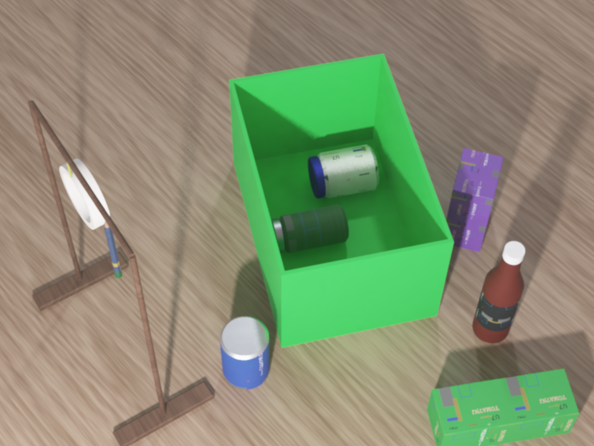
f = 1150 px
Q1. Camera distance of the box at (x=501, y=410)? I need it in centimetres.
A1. 170 centimeters.

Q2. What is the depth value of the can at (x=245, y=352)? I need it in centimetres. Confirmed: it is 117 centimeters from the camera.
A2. 117 centimeters.

